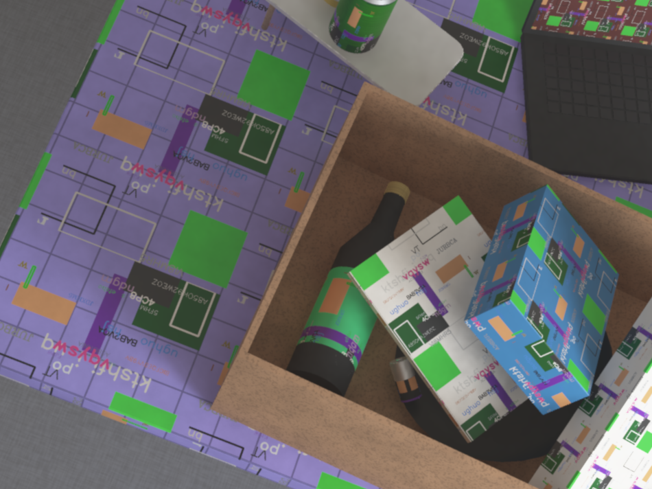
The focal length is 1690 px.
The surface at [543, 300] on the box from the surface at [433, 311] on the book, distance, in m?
~0.15 m

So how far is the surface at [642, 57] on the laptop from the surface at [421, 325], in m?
~0.62 m

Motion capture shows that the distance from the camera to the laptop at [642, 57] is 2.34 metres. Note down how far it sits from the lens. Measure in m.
2.34 m

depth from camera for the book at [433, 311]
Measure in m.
~1.96 m

